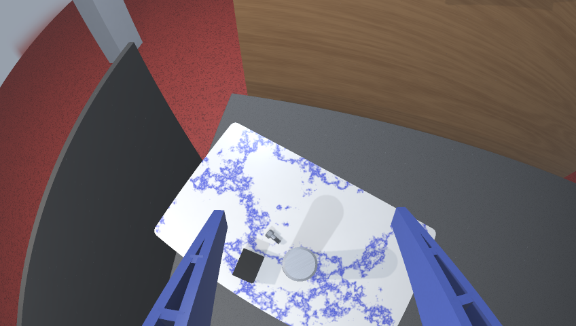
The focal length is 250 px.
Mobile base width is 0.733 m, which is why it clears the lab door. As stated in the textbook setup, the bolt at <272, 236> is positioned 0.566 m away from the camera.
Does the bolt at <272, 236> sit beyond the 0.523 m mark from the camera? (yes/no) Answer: Yes.
